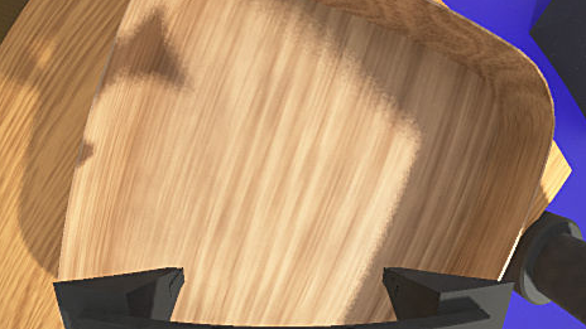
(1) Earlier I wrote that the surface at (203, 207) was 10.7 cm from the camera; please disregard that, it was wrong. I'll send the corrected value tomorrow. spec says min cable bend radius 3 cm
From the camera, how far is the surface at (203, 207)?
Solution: The z-distance from the camera to the surface at (203, 207) is 25.4 cm.
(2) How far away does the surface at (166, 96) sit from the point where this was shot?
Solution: The camera depth at the surface at (166, 96) is 24.6 cm.
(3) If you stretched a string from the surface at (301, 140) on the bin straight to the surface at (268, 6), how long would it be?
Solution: The segment joining the surface at (301, 140) on the bin and the surface at (268, 6) has a length of 10.7 cm.
